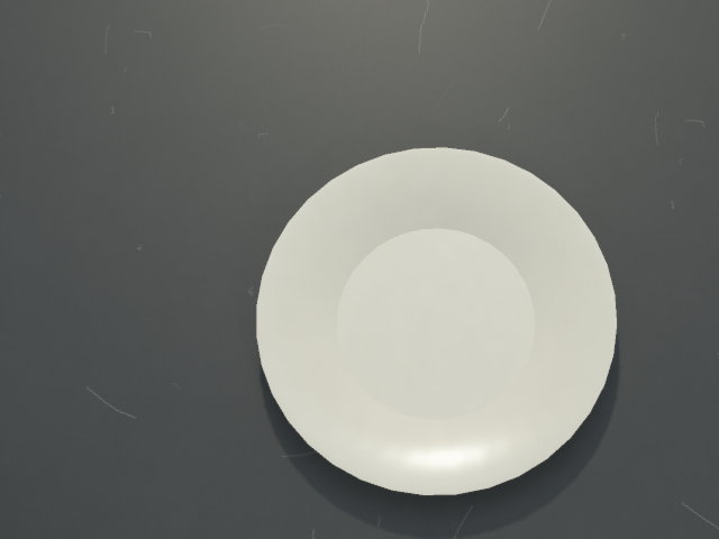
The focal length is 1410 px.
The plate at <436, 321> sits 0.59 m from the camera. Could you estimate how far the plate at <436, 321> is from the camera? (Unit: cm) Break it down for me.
Distance = 59.0 cm (given)
So the depth is 59.0 cm.
